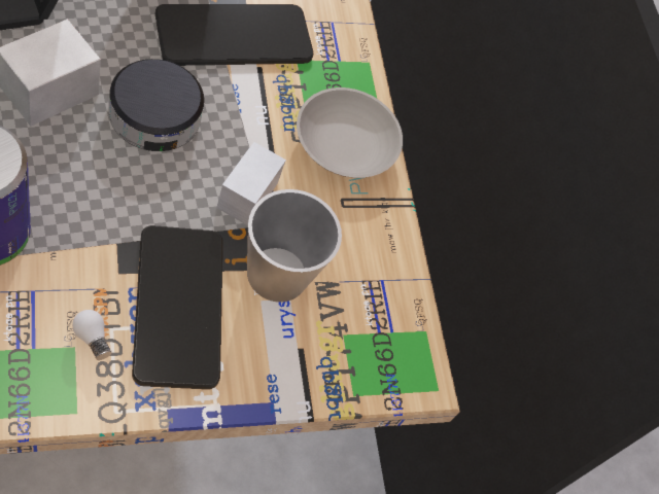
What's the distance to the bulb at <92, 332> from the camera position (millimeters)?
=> 794 millimeters
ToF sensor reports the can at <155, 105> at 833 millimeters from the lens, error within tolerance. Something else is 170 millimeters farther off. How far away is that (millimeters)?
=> 1003 millimeters
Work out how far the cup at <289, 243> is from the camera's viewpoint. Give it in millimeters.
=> 821 millimeters
